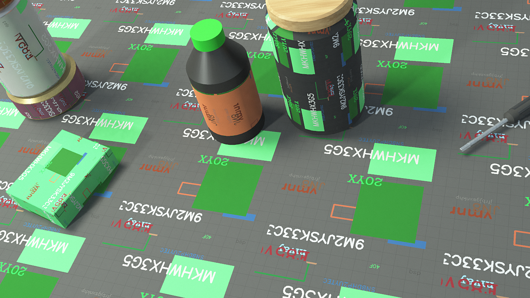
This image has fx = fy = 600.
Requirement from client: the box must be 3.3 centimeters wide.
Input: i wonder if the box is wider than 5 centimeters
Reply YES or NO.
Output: YES.
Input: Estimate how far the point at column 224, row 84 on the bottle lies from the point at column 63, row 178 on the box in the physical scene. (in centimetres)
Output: 19.1
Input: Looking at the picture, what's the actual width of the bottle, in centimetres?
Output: 5.8
